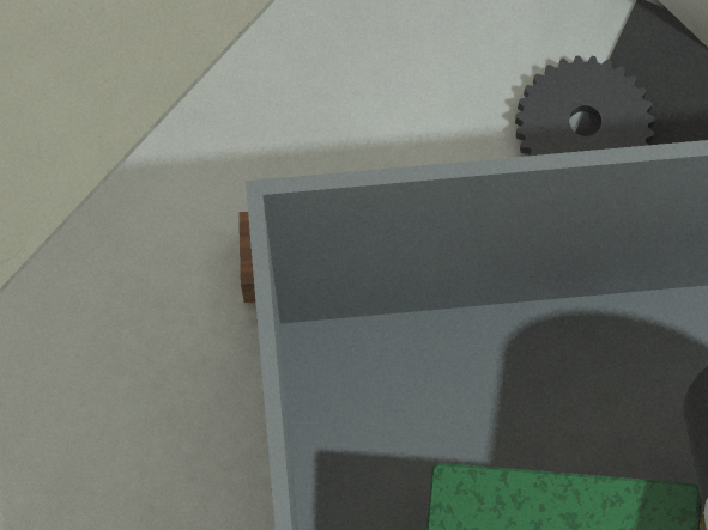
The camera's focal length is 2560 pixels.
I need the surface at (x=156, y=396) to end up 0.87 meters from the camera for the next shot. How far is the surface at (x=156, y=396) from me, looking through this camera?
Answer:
0.931 meters
